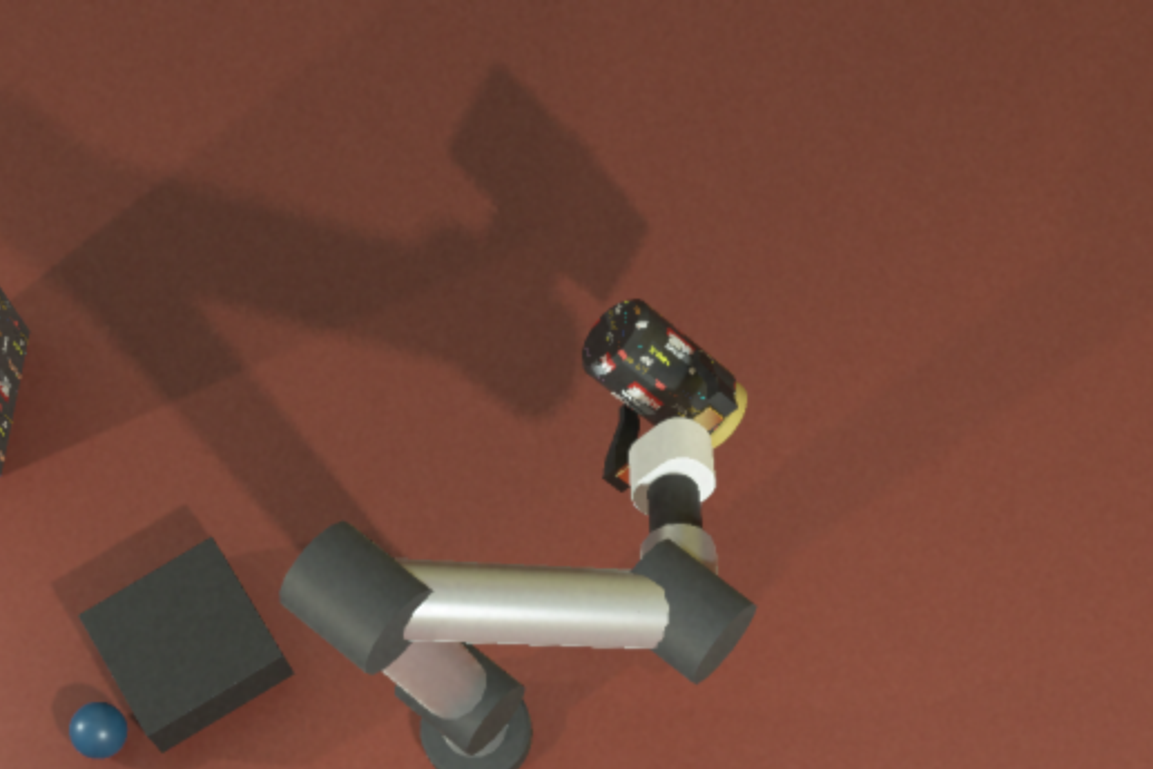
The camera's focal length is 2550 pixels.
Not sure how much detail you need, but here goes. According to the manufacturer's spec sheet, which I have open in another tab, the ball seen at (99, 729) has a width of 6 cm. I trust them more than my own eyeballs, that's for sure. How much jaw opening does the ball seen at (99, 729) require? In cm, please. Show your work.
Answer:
Actual span ≈ 6.0 cm (given)
There's nothing to calculate: the width is 6.0 cm.
